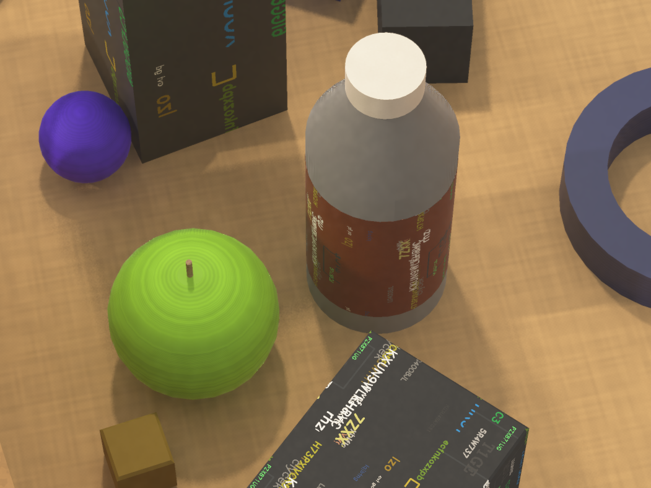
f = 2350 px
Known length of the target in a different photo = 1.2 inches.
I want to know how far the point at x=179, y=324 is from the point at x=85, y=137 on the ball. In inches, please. roughly 4.5 inches
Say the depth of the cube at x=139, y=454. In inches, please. roughly 36.7 inches
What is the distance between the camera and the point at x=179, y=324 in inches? roughly 36.3 inches
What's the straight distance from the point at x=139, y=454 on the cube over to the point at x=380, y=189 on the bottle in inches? roughly 5.8 inches
